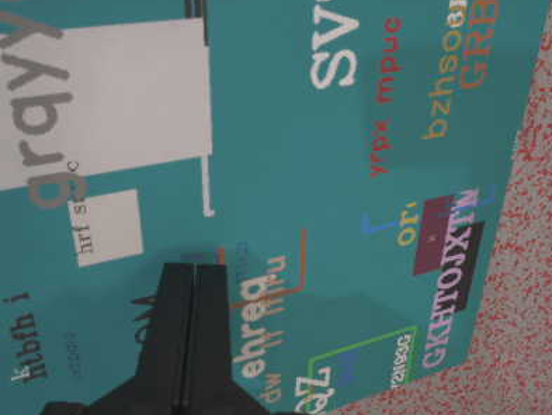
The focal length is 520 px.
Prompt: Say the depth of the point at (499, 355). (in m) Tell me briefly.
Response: It's 0.311 m away.

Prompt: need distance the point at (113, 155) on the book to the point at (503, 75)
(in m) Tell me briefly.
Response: Approximately 0.121 m.

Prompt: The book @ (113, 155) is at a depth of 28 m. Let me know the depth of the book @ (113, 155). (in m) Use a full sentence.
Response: Roughly 0.121 m. The 28 m figure must have the wrong number or unit.

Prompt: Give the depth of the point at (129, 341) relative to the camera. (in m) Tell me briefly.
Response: Its depth is about 0.149 m.

